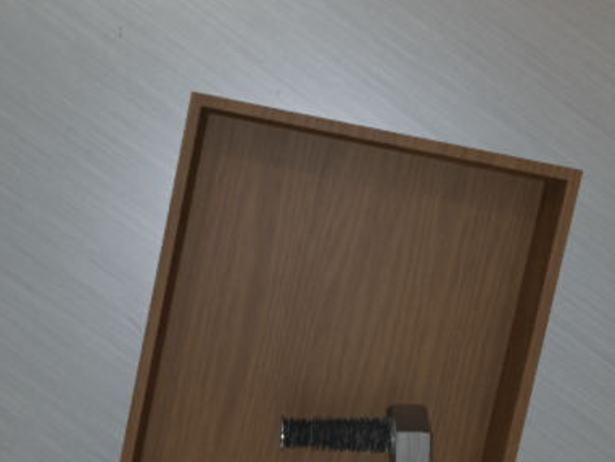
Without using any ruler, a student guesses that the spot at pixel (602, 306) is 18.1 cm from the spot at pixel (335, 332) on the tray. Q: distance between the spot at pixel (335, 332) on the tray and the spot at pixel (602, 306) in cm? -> 9.4
